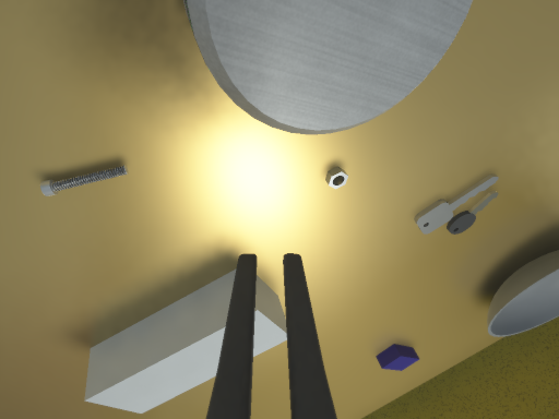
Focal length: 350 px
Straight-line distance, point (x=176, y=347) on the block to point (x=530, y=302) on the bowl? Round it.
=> approximately 38 centimeters
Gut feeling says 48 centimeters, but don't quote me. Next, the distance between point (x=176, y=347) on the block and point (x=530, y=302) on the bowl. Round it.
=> approximately 38 centimeters
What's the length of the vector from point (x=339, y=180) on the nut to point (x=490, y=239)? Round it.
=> approximately 17 centimeters
